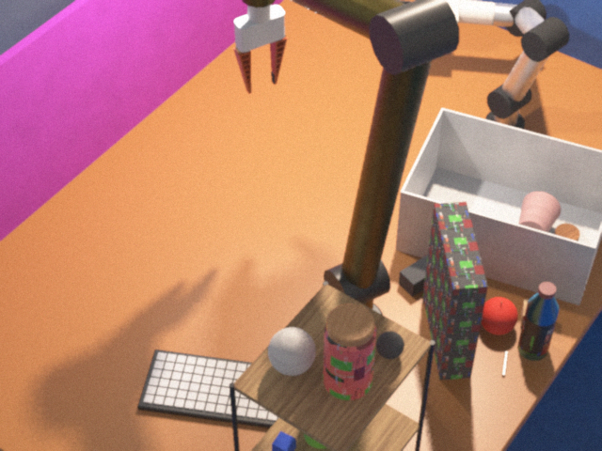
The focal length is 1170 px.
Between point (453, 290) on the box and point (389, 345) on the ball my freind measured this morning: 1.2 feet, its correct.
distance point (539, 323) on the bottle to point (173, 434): 2.2 feet
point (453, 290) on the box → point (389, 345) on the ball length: 1.2 feet
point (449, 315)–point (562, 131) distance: 2.5 feet
